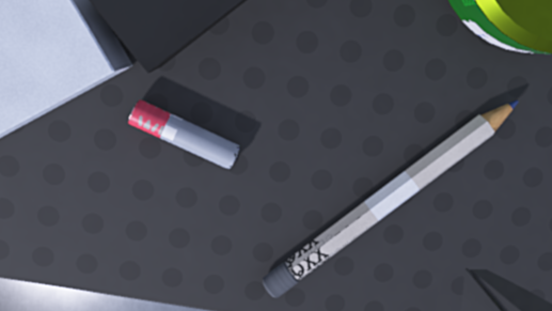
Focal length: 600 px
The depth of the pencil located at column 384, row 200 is 9.7 inches.
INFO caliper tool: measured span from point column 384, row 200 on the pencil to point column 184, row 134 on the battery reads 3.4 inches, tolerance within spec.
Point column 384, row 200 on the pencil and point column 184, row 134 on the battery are 3.4 inches apart.
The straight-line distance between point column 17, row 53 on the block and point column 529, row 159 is 8.1 inches.
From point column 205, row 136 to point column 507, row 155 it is 5.1 inches.
